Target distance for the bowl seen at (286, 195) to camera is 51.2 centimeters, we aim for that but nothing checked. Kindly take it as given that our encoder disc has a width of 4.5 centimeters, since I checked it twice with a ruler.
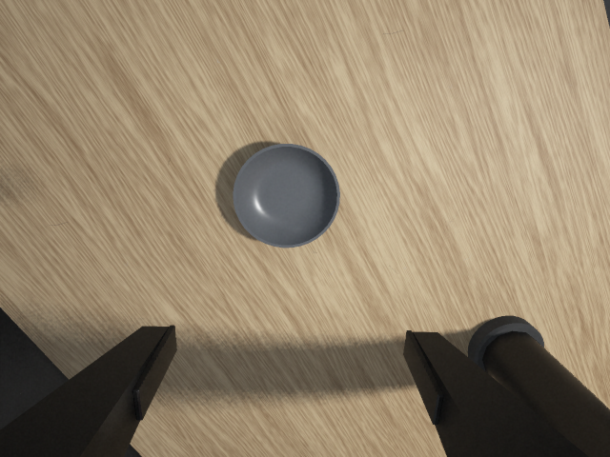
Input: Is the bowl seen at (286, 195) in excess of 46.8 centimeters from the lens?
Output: no
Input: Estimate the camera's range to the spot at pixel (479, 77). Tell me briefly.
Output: About 37.8 centimeters.
